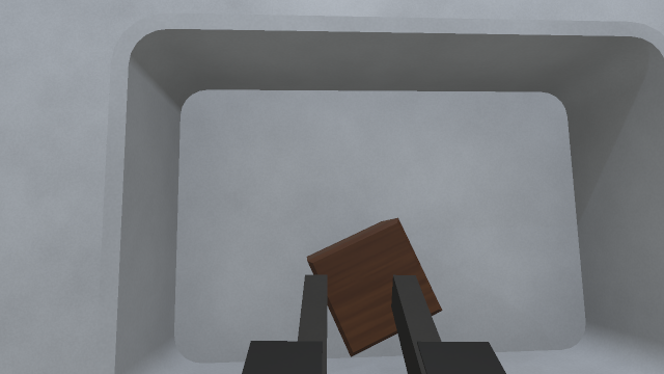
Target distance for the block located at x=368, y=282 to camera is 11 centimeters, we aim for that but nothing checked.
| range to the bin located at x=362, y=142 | 18 centimeters |
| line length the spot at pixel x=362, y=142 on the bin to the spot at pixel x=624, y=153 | 10 centimeters |
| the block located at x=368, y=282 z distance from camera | 13.8 centimeters |
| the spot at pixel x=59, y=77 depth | 17.8 centimeters |
